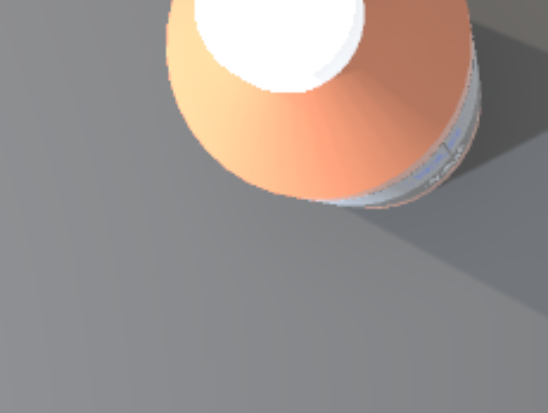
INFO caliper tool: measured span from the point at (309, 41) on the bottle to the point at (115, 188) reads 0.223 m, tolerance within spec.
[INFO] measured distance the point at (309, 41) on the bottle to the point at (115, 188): 0.223 m
